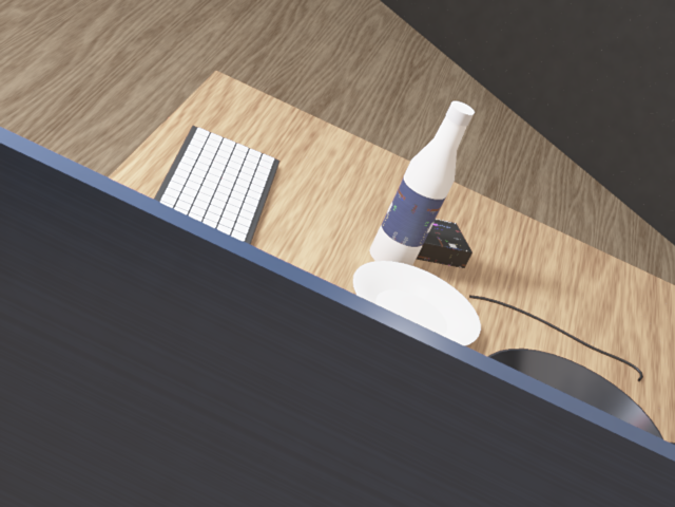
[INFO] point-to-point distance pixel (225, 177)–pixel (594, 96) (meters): 2.79
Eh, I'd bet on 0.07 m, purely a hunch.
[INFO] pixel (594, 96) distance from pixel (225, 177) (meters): 2.79
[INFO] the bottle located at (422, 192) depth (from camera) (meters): 1.65
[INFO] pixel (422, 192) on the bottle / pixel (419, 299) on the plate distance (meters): 0.13
